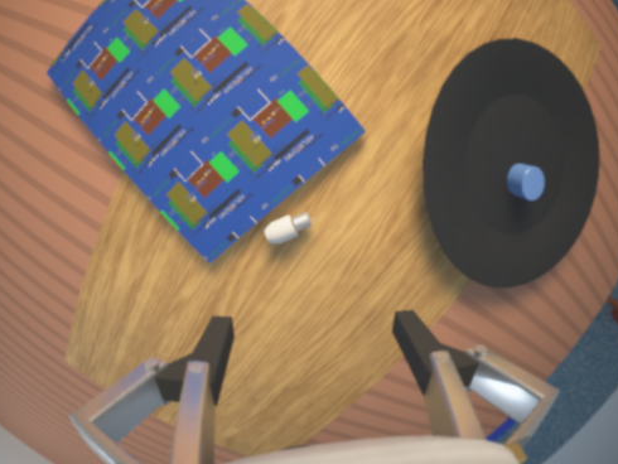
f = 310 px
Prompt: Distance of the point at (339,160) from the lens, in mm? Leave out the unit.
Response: 231

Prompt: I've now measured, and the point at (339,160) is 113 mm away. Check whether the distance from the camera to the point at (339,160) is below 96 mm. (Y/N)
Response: N

